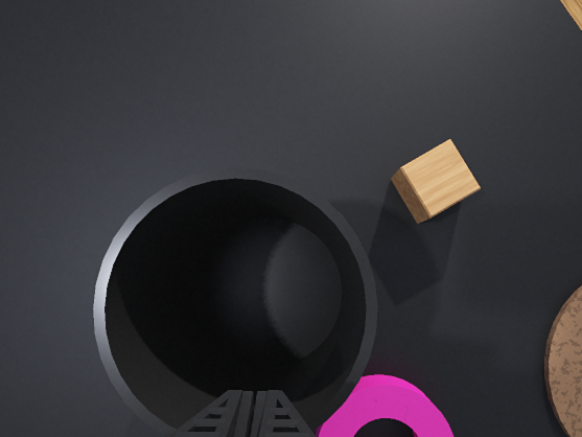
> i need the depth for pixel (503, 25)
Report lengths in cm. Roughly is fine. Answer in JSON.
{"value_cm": 23}
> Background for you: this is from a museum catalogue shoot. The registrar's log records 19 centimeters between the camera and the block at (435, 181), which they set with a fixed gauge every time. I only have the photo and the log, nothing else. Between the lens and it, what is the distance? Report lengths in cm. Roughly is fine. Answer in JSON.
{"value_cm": 19}
